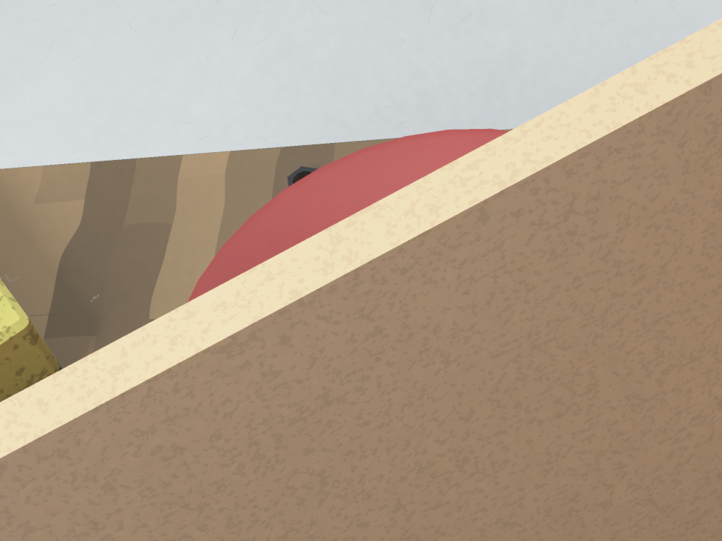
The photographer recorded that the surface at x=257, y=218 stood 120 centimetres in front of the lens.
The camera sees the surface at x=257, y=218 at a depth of 120 centimetres.
